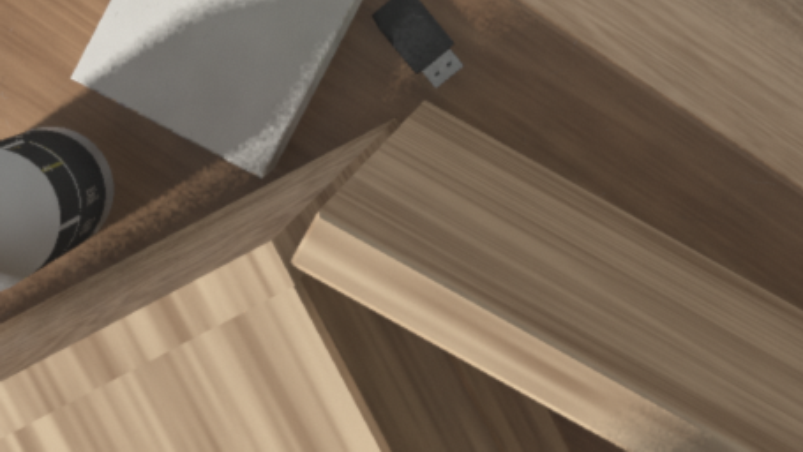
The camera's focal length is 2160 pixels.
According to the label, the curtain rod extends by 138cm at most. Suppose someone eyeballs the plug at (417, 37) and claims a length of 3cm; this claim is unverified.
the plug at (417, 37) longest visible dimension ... 4cm
